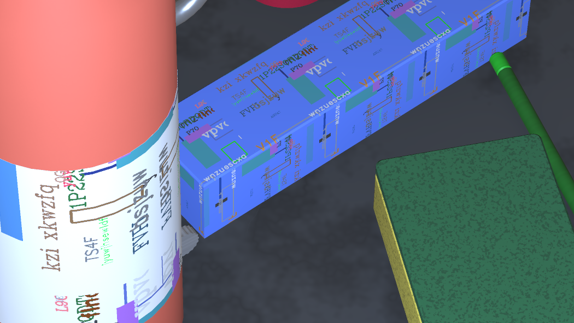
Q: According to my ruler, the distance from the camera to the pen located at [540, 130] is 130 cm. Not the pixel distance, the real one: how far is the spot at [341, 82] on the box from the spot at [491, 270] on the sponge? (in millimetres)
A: about 112mm
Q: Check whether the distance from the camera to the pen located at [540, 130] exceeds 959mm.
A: yes
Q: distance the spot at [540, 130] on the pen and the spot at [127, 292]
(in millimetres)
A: about 225mm
